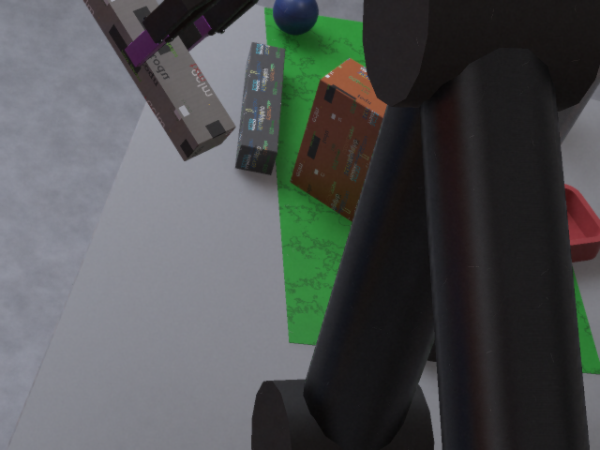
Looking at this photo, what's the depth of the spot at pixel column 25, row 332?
251.7 cm
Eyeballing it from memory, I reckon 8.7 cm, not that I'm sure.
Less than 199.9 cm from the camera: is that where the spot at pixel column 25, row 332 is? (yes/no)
no
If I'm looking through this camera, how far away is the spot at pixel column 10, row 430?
235.4 cm
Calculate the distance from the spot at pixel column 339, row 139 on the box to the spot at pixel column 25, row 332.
119.1 cm
